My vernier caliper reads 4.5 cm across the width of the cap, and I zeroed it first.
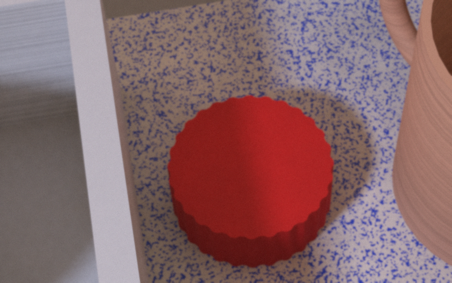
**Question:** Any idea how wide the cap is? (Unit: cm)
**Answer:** 4.5

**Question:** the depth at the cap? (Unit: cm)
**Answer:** 29.8

